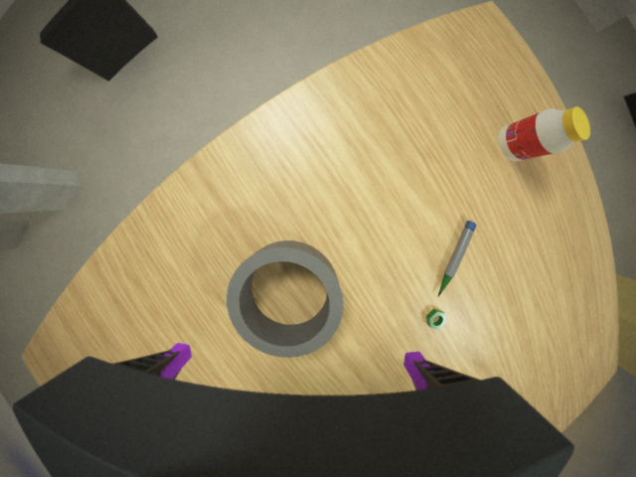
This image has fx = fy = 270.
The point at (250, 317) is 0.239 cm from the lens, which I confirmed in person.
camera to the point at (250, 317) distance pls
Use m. Roughly 0.239 metres. The 0.239 cm figure must have the wrong number or unit.
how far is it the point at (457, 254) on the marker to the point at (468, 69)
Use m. around 0.217 metres
